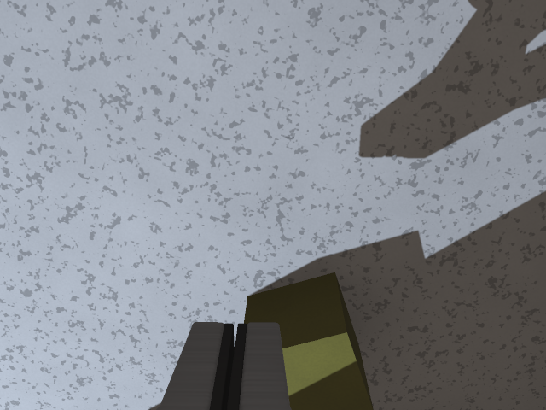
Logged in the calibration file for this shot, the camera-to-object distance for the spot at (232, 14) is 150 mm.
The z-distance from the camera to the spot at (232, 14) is 150 mm.
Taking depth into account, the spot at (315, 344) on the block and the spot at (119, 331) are 97 mm apart.
